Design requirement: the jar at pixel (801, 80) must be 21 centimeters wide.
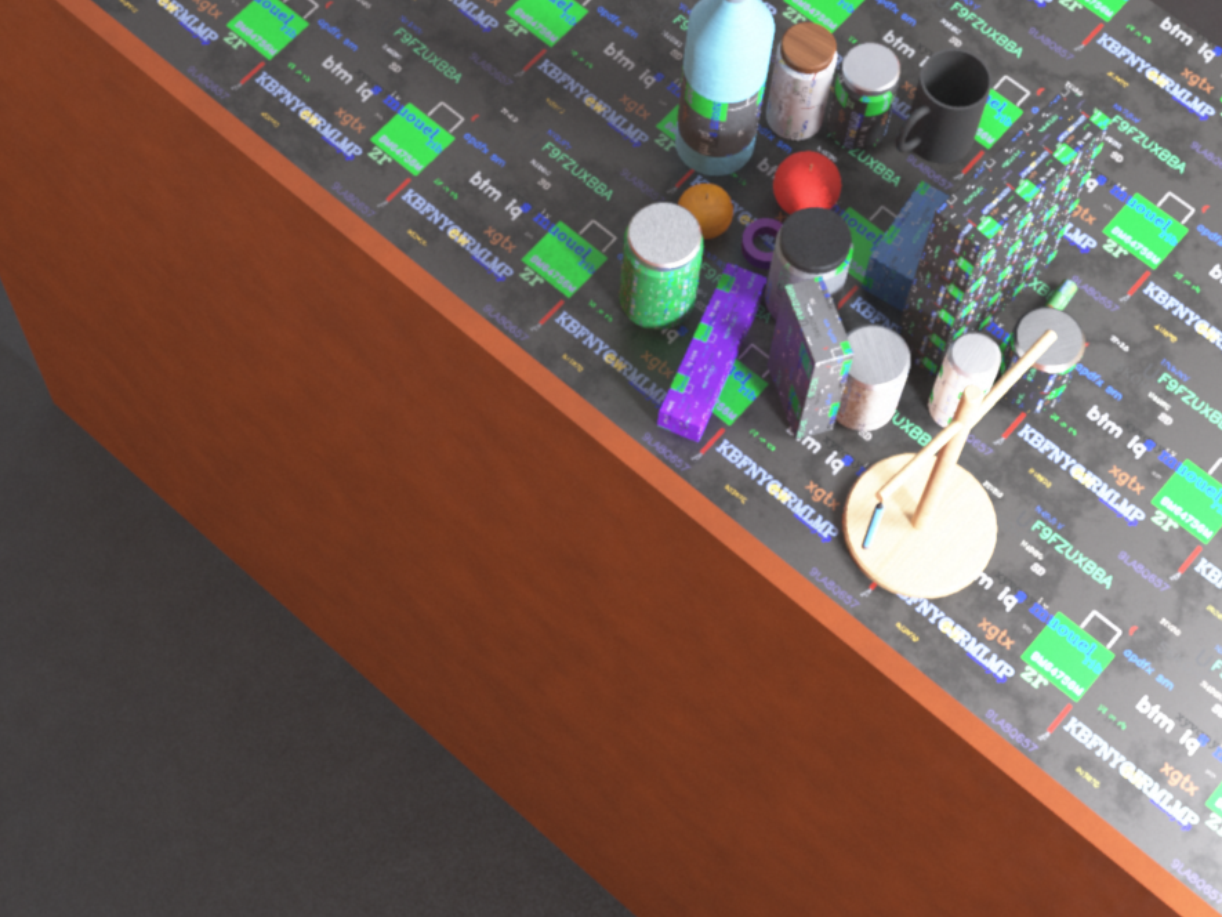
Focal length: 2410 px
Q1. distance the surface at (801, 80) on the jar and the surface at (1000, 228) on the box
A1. 35 centimeters

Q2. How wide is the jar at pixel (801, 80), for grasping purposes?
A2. 6 centimeters

